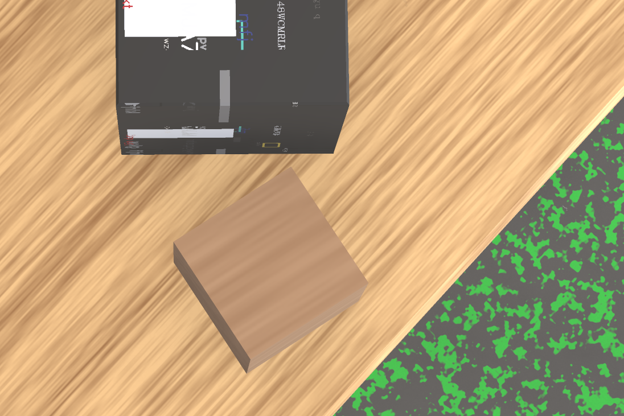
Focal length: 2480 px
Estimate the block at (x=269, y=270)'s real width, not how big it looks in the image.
approximately 4.7 centimeters
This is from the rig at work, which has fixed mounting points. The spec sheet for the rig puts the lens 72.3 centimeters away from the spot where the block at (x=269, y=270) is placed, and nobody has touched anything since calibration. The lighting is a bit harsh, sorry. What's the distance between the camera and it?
72.3 centimeters
